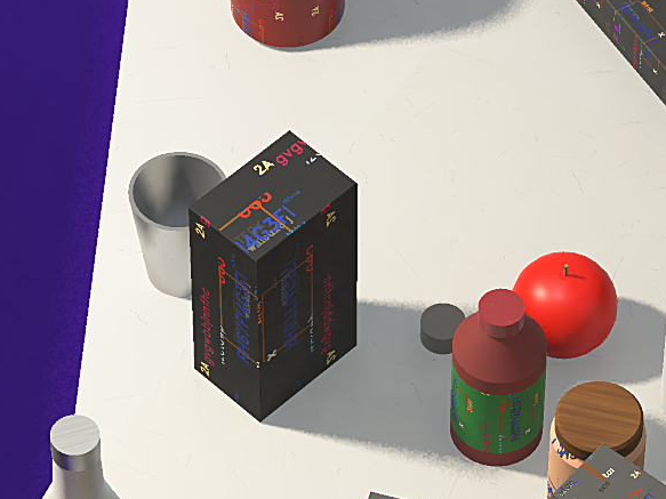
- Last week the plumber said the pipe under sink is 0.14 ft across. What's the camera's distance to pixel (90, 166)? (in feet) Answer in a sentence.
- I'd estimate 14.2 ft.
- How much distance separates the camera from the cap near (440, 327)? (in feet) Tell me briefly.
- Looks like 11.1 ft.
